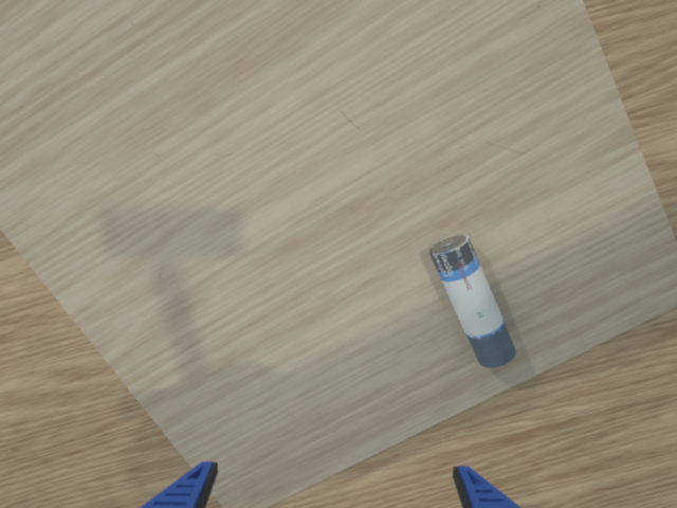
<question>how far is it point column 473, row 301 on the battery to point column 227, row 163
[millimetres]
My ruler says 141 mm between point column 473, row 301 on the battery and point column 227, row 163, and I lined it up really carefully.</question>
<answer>141 millimetres</answer>
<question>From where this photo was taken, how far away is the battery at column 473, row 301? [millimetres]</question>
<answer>roughly 224 millimetres</answer>
